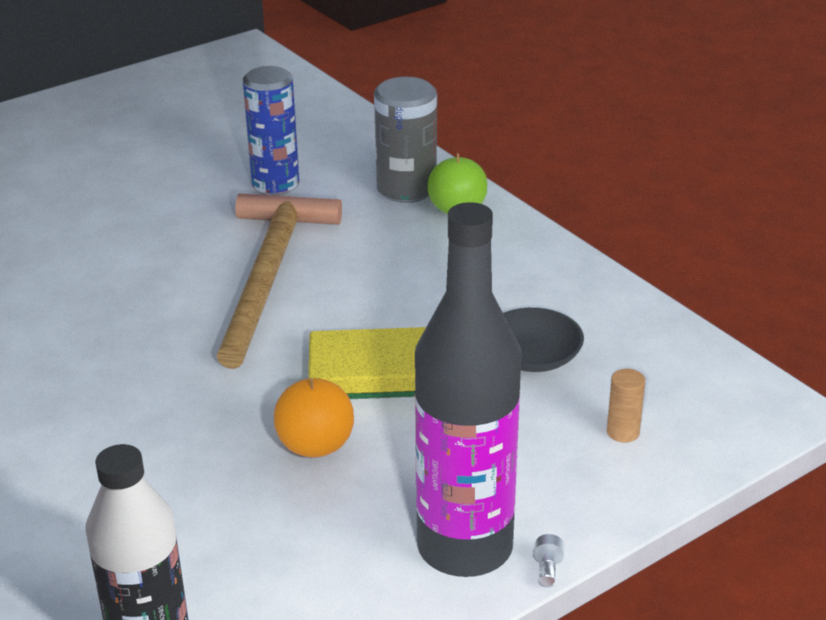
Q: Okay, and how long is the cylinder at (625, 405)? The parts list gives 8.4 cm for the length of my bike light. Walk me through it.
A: Depth ≈ 119.2 cm
Edge pixels: (622, 442), (629, 369)
Size in the image = √((629 - 622)² + (442 - 369)²) = 73 px
Focal length ≈ 1410 px
Physical size = depth · size in the image / focal length = 119.2 · 73 / 1410 = 6.2 cm
